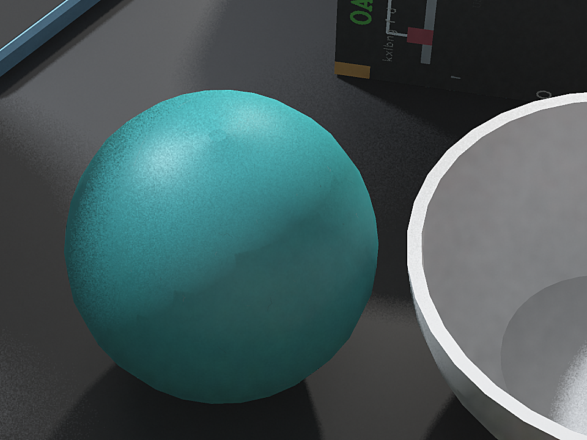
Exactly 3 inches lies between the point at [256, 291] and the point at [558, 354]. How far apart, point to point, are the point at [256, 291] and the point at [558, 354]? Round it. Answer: 3 inches
